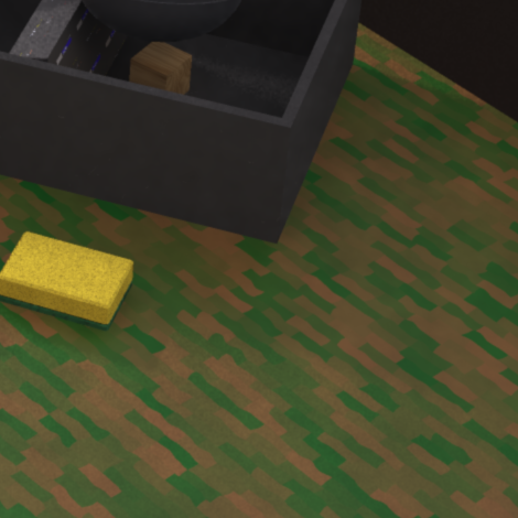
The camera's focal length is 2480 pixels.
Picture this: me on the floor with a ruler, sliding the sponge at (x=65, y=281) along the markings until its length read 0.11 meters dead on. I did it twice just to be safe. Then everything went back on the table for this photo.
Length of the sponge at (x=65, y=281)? 0.11 meters
